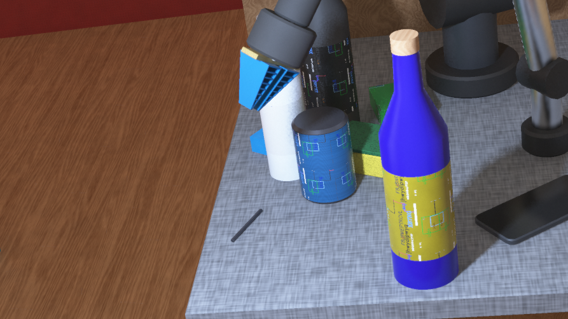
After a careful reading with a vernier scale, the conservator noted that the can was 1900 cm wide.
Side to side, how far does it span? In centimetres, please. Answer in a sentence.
Roughly 7 cm. The 1900 cm figure must have the wrong number or unit.
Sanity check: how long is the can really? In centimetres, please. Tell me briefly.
Somewhere around 13 cm.
